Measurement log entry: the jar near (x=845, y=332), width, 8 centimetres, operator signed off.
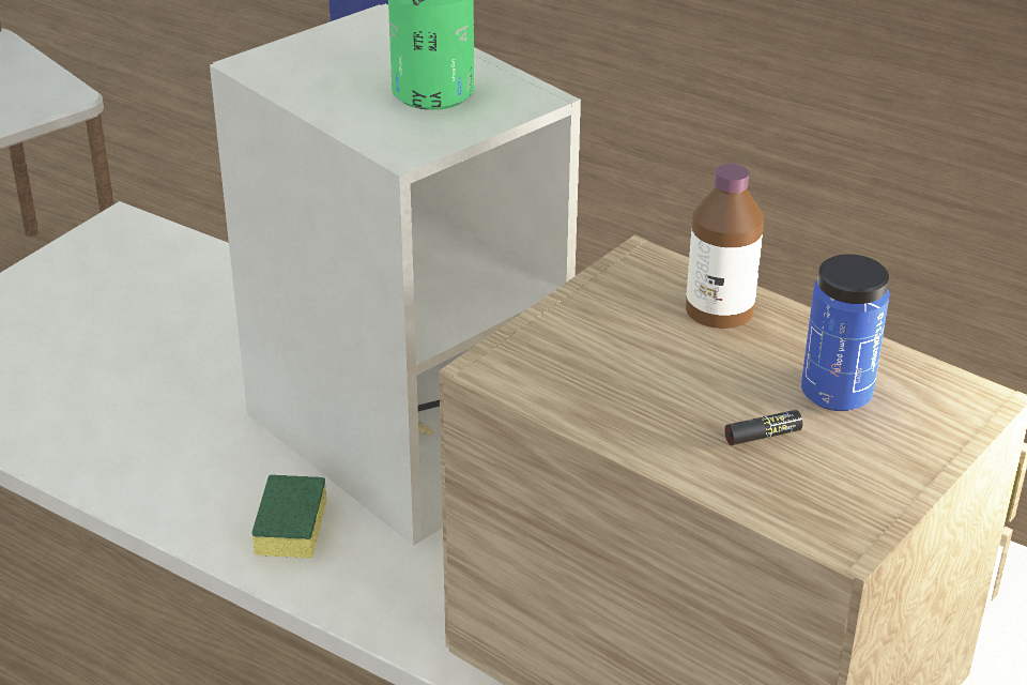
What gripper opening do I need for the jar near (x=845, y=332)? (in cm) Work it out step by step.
True size ≈ 8.0 cm, as given
So the width is 8.0 cm.
